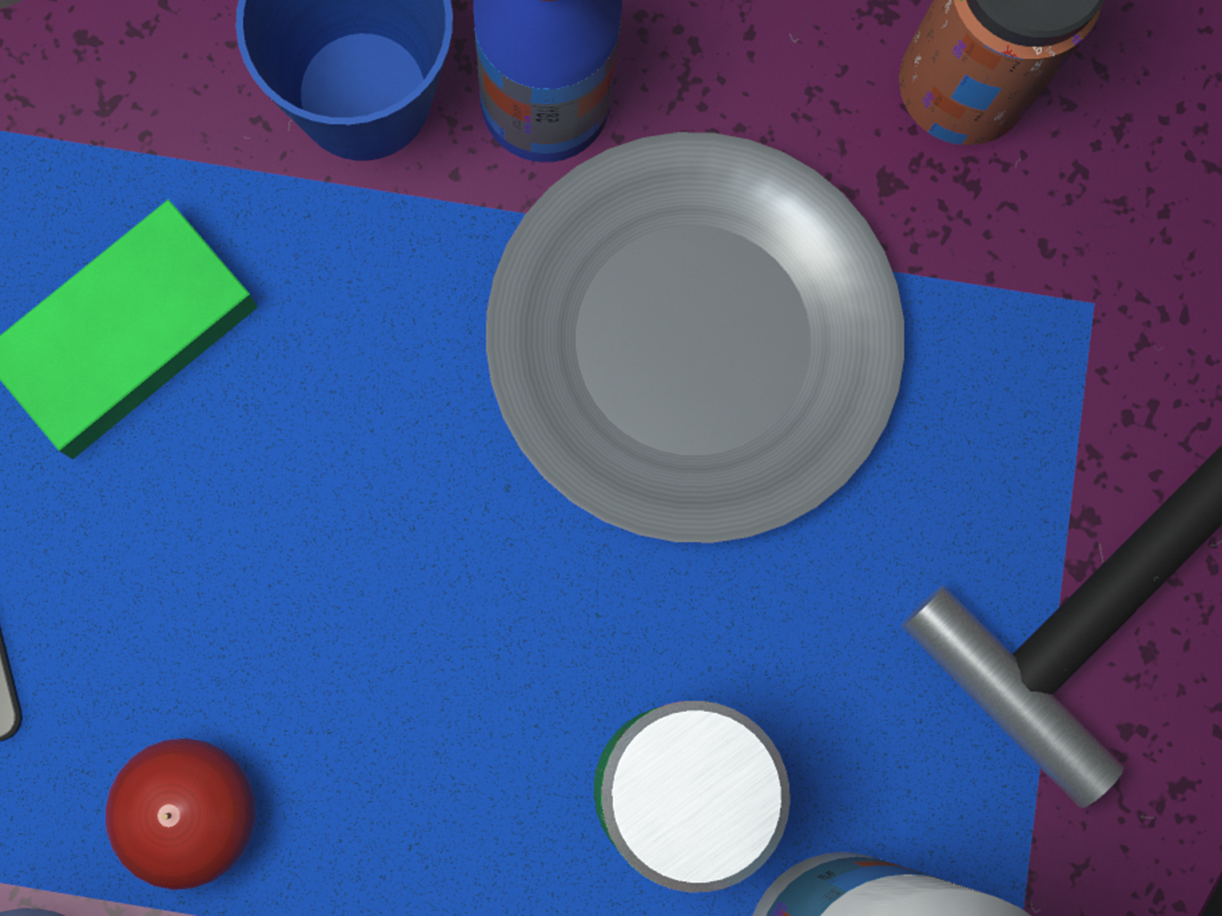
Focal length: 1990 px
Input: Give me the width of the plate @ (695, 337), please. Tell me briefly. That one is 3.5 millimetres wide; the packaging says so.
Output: 3.5 millimetres can't be right. It looks like about 189 millimetres.
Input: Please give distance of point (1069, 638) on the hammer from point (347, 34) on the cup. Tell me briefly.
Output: I'd say 431 millimetres.
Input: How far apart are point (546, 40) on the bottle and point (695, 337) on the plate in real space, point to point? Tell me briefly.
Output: 179 millimetres or so.
